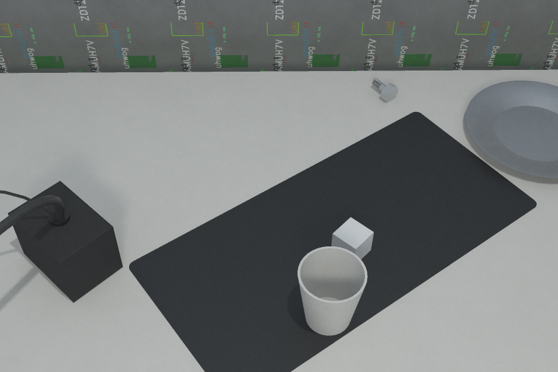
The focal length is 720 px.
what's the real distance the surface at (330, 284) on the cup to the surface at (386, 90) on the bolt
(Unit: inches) About 15.9 in
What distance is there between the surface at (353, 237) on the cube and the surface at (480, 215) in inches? About 8.1 in
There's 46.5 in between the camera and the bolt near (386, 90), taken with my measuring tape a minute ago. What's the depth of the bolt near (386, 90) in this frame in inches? 46.5 in
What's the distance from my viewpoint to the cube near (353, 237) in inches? About 37.4 in
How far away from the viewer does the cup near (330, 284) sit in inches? About 35.9 in
